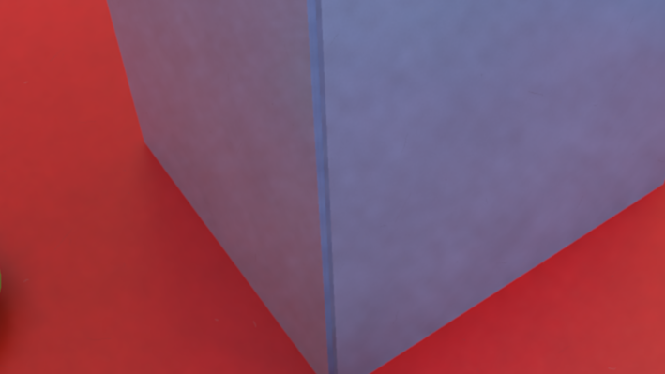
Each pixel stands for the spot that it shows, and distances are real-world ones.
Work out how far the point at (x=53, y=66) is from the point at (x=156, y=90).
195mm
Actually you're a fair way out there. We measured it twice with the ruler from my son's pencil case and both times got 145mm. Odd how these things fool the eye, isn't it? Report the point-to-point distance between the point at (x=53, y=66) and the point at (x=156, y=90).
145mm
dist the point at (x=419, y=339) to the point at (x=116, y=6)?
201mm
